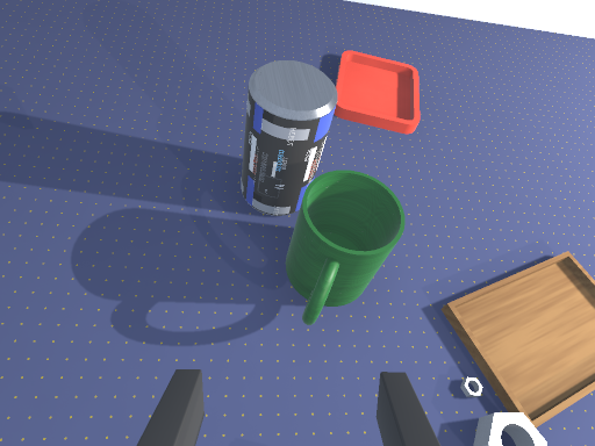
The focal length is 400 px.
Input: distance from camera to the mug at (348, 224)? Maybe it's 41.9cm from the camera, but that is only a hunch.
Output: 35.1cm
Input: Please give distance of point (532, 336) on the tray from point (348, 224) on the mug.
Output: 18.2cm
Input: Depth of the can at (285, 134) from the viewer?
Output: 28.7cm
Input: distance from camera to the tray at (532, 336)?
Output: 34.1cm
